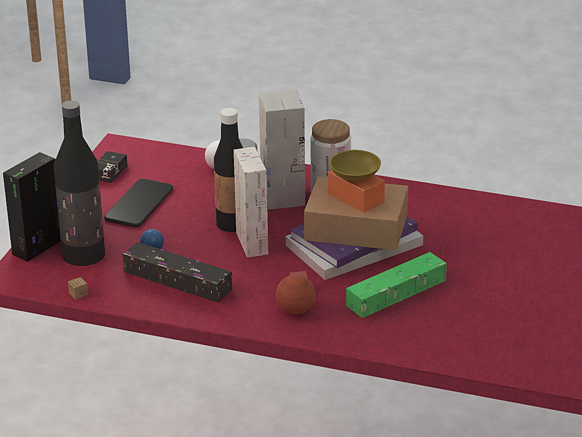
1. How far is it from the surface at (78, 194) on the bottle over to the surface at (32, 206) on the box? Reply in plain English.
From the surface at (78, 194) on the bottle to the surface at (32, 206) on the box it is 10 centimeters.
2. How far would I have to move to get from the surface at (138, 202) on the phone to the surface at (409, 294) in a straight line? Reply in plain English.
In the real scene, the surface at (138, 202) on the phone and the surface at (409, 294) are separated by 57 centimeters, point to point.
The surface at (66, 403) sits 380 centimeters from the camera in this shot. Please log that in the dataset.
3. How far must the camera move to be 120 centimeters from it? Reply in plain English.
That comes to 260 centimeters.
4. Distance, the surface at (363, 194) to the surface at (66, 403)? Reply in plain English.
Straight-line distance, the surface at (363, 194) to the surface at (66, 403): 108 centimeters.
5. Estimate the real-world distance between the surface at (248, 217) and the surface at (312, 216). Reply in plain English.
The direct distance between the surface at (248, 217) and the surface at (312, 216) works out to 11 centimeters.
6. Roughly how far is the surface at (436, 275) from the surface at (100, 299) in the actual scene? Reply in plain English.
The distance from the surface at (436, 275) to the surface at (100, 299) is 58 centimeters.
